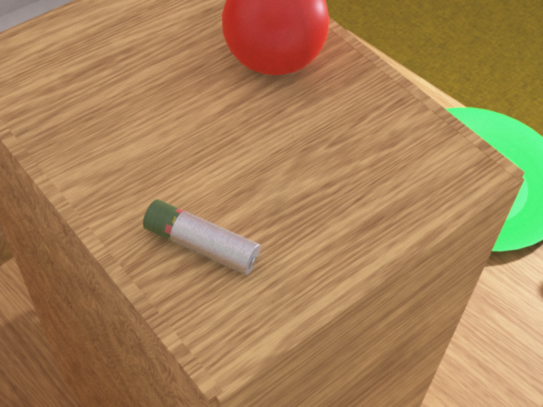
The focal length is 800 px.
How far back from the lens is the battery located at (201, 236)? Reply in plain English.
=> The range from the camera to the battery located at (201, 236) is 431 millimeters.
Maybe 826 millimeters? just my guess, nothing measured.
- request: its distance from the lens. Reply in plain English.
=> Along the camera's viewing axis, the battery located at (201, 236) is 431 millimeters out.
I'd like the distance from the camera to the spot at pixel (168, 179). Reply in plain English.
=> The camera depth at the spot at pixel (168, 179) is 476 millimeters.
